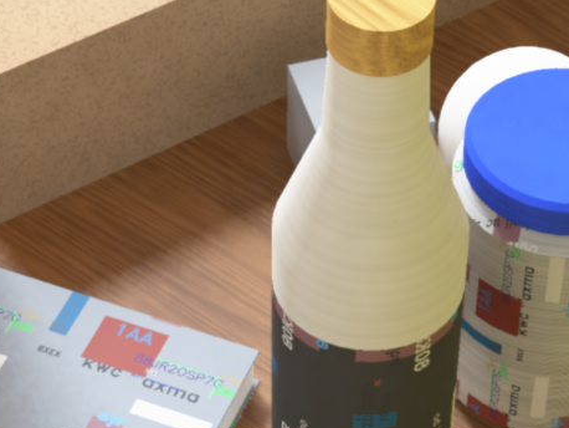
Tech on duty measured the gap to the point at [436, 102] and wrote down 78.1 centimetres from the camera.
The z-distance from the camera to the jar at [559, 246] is 62.6 centimetres.
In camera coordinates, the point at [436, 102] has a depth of 78.1 centimetres.
